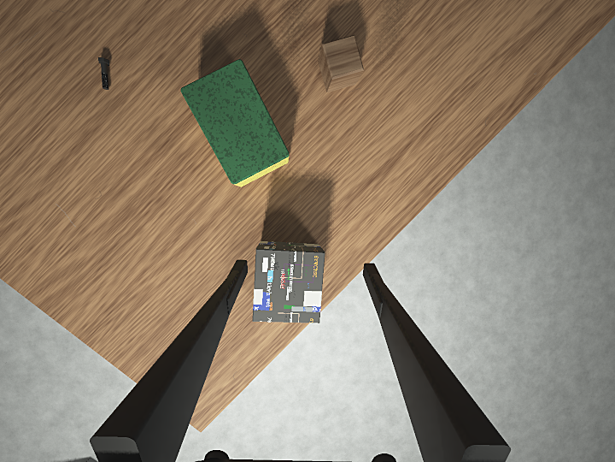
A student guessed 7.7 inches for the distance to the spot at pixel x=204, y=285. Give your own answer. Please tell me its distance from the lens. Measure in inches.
10.6

